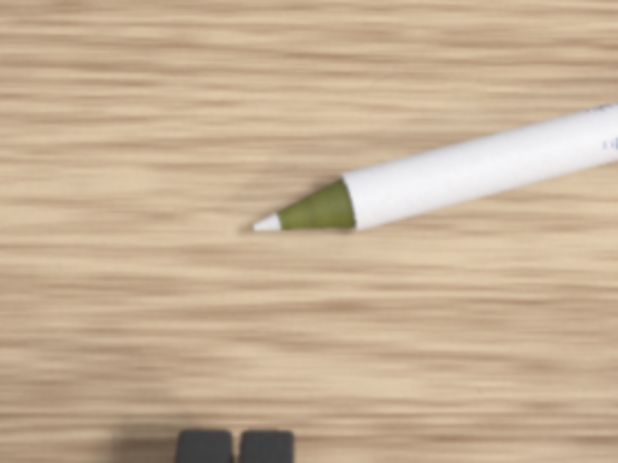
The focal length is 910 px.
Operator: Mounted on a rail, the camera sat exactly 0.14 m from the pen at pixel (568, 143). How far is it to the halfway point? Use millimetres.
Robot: 70 mm
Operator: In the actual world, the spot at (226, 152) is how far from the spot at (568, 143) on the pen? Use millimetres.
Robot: about 55 mm
